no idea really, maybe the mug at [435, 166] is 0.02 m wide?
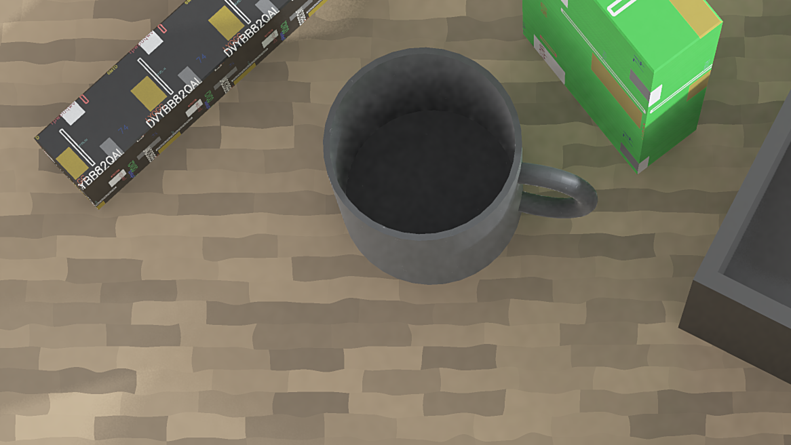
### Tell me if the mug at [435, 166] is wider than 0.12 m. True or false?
False

